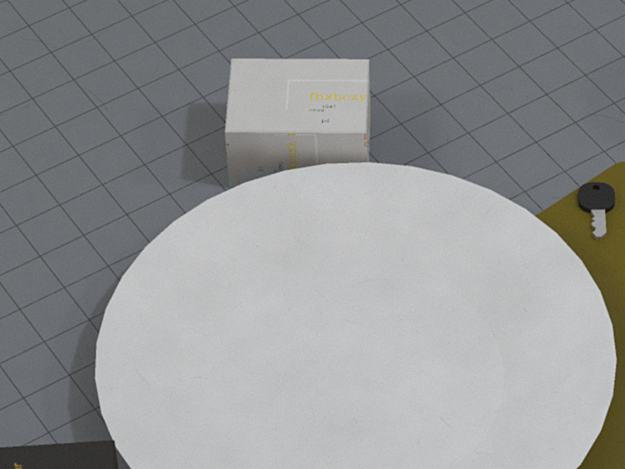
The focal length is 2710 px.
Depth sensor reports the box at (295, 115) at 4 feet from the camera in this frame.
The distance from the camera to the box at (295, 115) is 4 feet.
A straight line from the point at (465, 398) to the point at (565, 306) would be 0.2 feet long.
